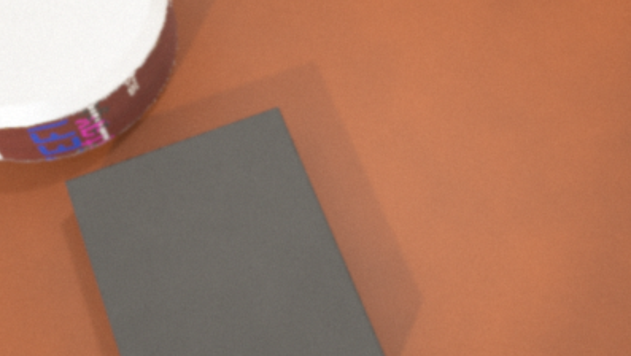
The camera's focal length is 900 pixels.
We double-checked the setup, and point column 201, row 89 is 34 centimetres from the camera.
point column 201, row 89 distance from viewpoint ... 34 centimetres
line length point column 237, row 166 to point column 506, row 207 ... 10 centimetres
